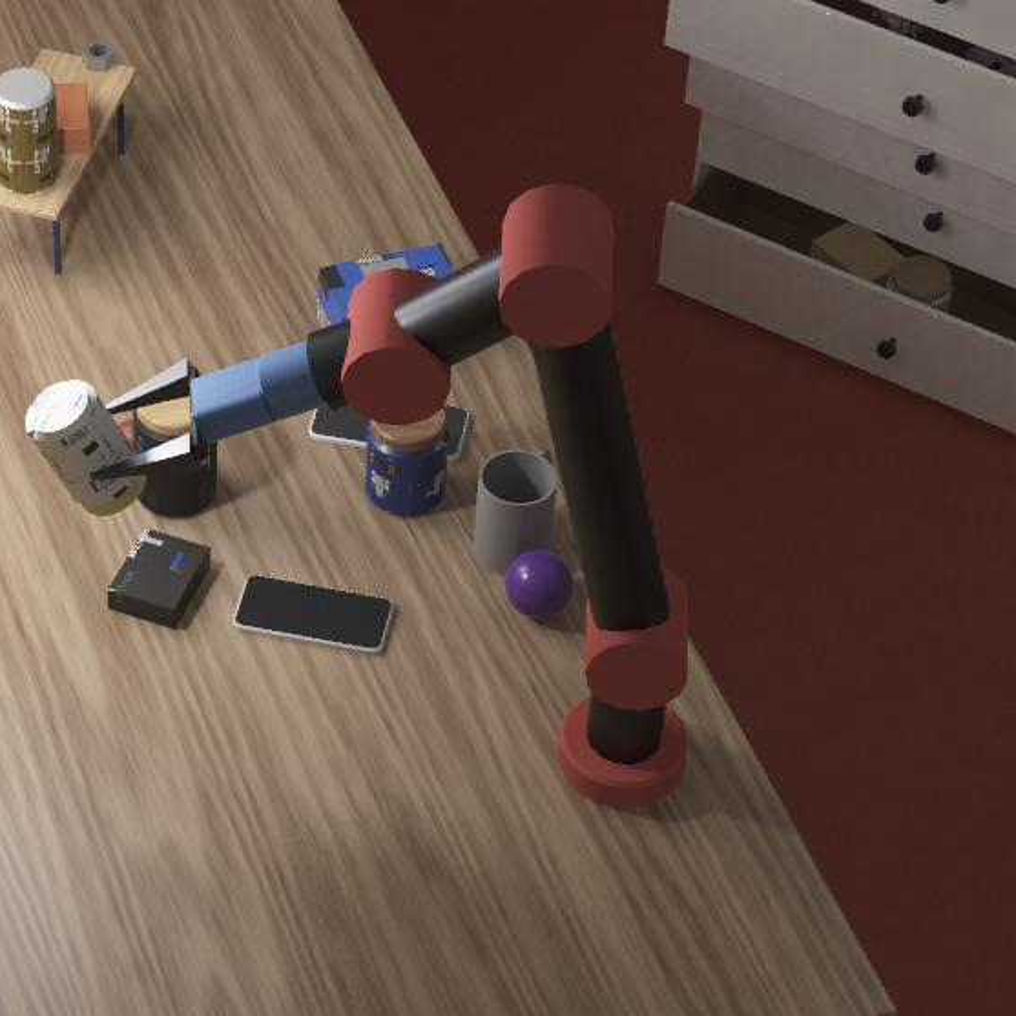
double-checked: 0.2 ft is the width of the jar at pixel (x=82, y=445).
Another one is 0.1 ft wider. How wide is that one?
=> 0.3 ft.
